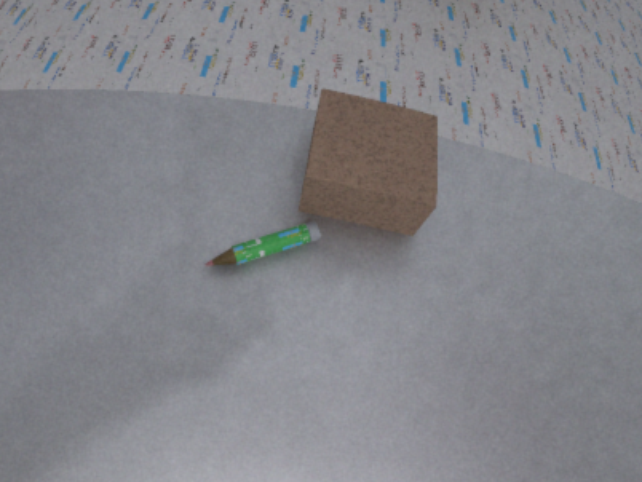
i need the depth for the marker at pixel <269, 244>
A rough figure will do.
I'd say 16 inches.
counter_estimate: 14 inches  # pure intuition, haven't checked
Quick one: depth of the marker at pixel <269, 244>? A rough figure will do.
That's 16 inches.
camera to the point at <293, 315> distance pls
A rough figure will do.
Its depth is about 15 inches.
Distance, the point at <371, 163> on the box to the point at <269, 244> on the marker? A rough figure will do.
I'd say 4 inches.
